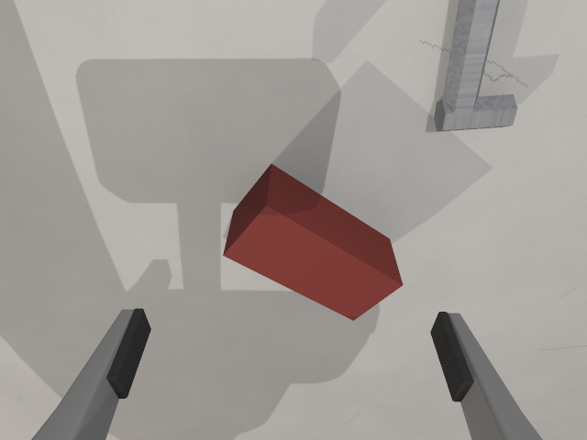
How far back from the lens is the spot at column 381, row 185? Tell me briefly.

Maybe 12.9 cm.

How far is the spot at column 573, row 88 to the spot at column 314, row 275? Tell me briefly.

Approximately 9.4 cm.

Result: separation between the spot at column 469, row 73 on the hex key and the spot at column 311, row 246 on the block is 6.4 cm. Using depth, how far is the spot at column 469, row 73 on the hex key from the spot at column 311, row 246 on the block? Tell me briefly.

Based on your figure, 6.4 cm.

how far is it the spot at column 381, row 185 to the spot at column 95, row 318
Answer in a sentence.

It comes to 14.7 cm.

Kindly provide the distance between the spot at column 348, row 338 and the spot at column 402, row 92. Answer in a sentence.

It comes to 12.4 cm.

